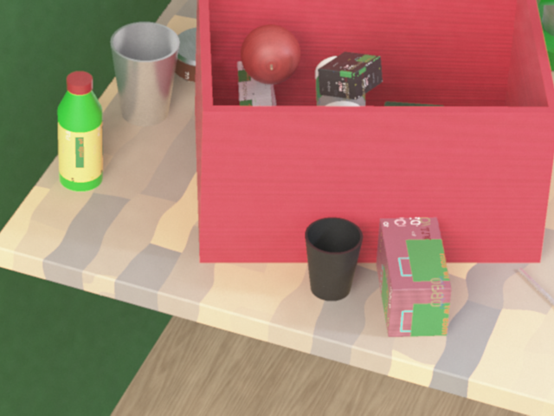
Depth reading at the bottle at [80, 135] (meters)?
about 3.08m
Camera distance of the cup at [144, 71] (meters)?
about 3.18m
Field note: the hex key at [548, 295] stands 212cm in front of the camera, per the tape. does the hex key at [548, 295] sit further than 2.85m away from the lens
no
